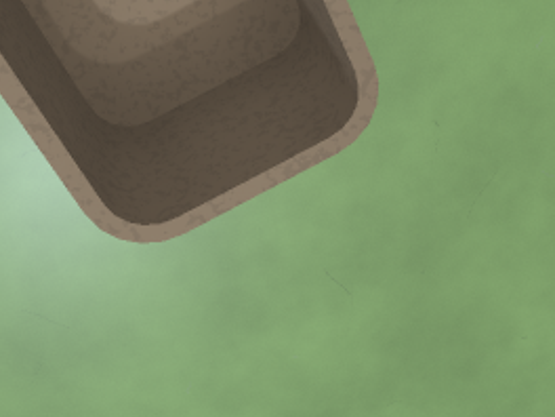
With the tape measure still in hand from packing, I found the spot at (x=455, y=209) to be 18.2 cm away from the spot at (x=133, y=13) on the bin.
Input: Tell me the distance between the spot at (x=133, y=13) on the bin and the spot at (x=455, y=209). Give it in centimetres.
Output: 18.2
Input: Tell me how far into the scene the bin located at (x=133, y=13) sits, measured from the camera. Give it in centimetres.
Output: 37.6
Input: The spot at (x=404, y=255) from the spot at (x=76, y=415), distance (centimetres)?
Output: 17.7
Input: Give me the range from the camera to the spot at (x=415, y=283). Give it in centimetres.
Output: 47.5
